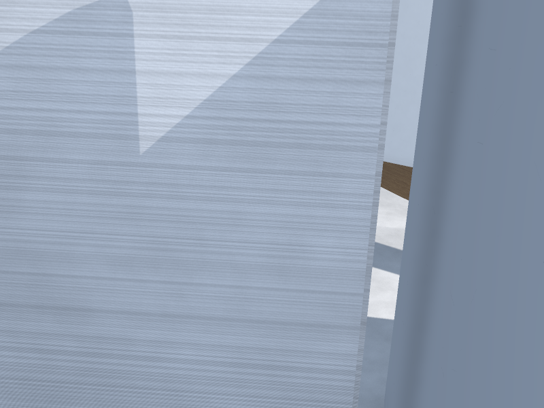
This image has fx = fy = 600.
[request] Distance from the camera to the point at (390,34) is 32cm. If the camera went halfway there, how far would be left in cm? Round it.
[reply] Going by the figure you gave, it's 16cm.
